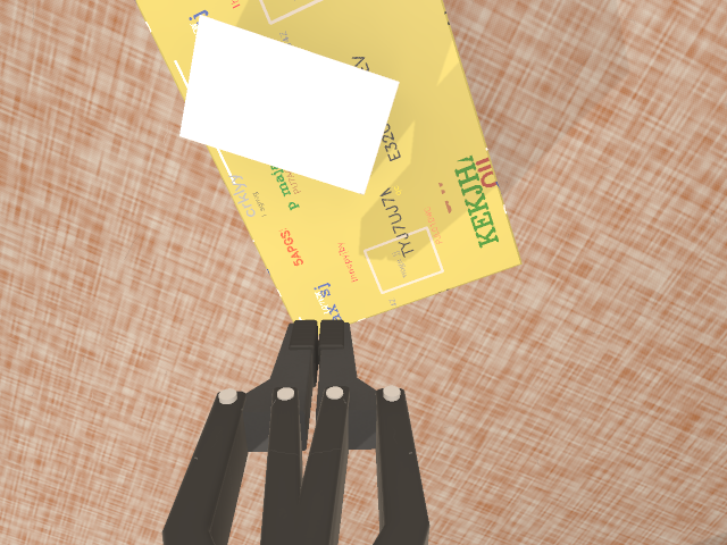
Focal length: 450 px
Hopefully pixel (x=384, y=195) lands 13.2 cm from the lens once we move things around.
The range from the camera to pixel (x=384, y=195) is 17.4 cm.
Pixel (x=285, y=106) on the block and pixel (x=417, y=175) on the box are 5.8 cm apart.
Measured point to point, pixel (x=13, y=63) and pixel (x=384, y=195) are 22.3 cm apart.
